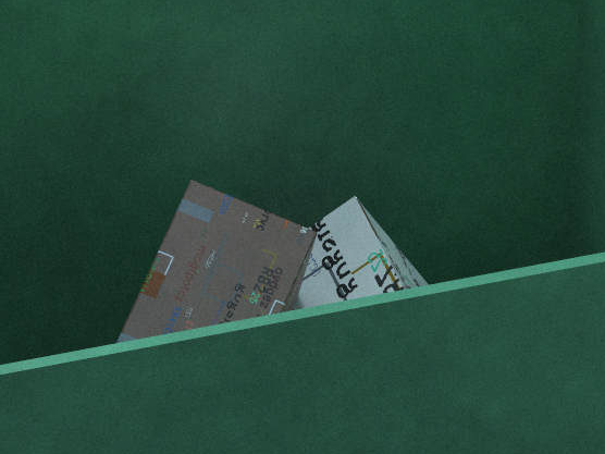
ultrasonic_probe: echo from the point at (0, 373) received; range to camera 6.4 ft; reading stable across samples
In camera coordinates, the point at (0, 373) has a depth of 6.4 ft.
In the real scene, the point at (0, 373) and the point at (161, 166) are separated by 1 ft, point to point.
